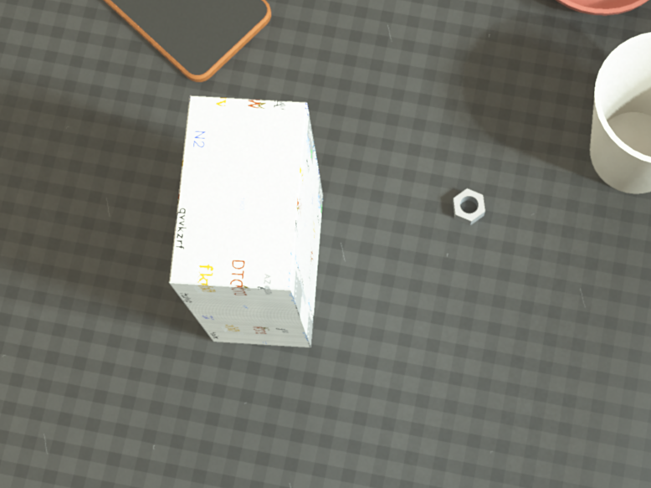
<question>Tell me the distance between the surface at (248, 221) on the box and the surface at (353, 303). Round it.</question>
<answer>roughly 0.17 m</answer>
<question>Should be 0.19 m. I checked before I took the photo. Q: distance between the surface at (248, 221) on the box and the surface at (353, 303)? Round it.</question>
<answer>0.19 m</answer>
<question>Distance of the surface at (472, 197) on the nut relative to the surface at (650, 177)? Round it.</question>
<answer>roughly 0.13 m</answer>
